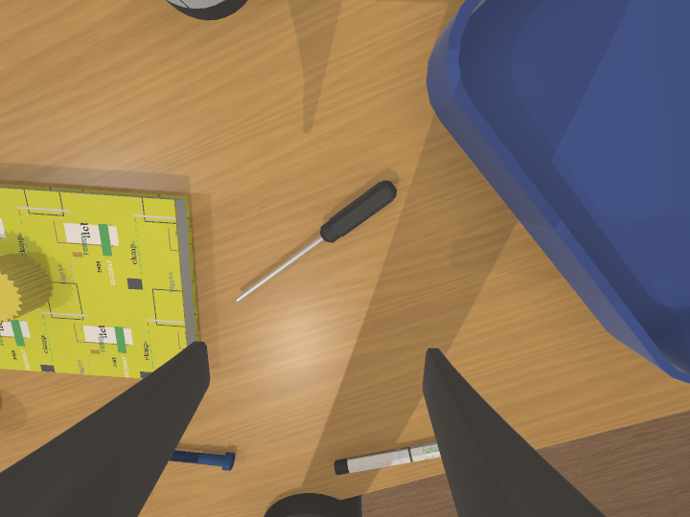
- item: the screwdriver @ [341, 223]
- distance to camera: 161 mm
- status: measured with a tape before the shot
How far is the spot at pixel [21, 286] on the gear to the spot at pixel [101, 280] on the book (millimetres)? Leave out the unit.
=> 30
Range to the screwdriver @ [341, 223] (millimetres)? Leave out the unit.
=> 161
